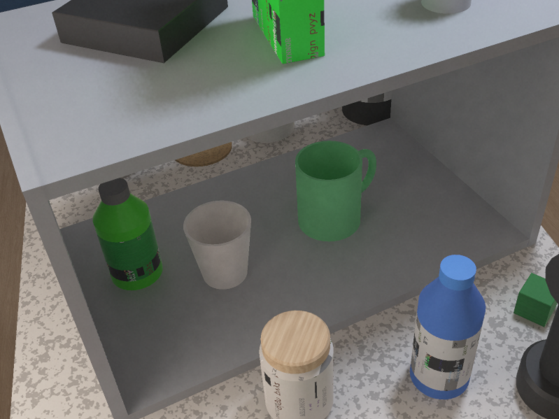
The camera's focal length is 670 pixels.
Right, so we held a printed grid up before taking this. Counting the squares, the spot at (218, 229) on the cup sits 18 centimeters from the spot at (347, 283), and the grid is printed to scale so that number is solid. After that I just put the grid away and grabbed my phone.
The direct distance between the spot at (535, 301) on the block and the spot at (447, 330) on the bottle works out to 18.8 centimeters.
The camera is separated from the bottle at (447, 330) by 65.9 centimeters.
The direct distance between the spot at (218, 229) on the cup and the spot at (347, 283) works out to 18 centimeters.
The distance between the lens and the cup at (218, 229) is 87.3 centimeters.
